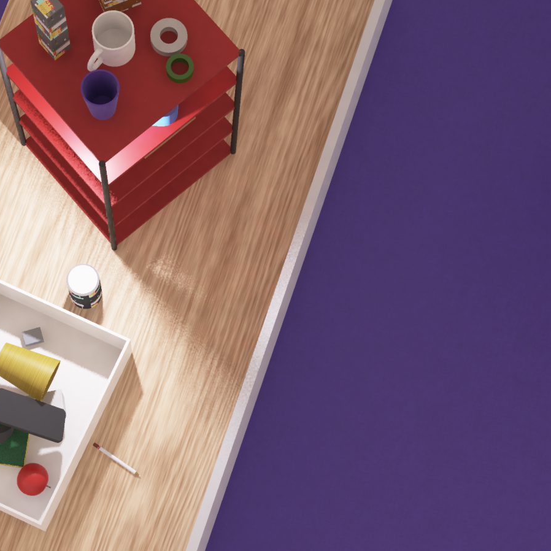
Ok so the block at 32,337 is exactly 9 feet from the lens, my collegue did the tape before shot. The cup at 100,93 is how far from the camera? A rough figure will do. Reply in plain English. The cup at 100,93 has a depth from the camera of 8 feet.
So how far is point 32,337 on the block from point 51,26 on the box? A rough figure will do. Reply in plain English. Taking depth into account, point 32,337 on the block and point 51,26 on the box are 2 feet apart.
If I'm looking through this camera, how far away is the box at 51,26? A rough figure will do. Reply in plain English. The range from the camera to the box at 51,26 is 8 feet.
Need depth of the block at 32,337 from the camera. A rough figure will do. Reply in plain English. The distance from the camera to the block at 32,337 is 9 feet.
